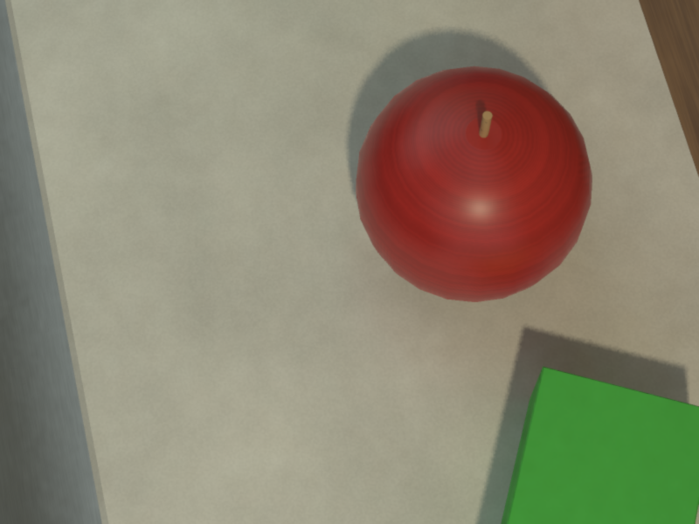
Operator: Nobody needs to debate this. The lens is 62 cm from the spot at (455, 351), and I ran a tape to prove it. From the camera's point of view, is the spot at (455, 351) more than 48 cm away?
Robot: yes
